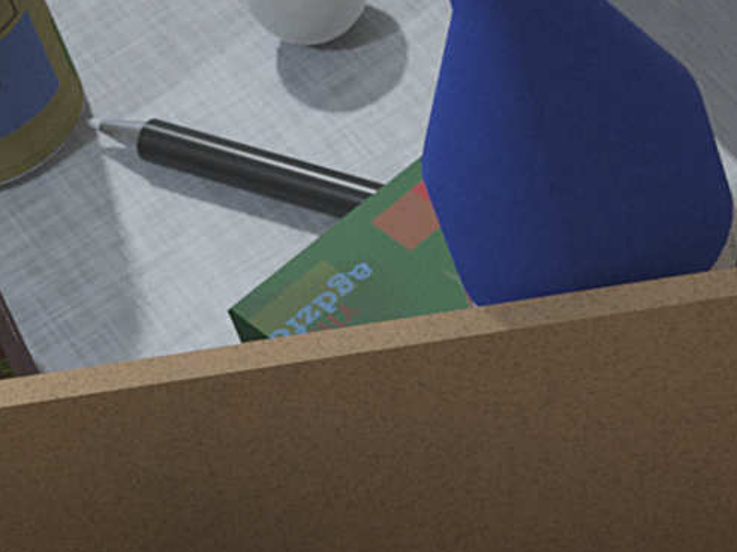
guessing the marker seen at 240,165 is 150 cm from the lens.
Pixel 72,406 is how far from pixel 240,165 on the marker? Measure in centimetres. 28.6 cm
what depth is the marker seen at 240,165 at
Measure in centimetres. 146.8 cm
